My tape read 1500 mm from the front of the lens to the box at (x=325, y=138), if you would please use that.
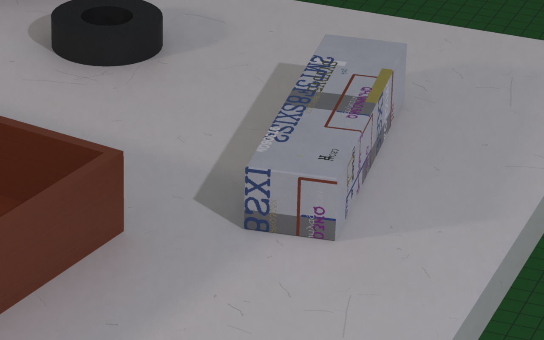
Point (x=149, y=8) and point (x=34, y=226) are 398 mm apart.
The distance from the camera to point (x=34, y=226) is 1383 mm.
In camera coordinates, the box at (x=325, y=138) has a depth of 1500 mm.
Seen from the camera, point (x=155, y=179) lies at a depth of 1540 mm.
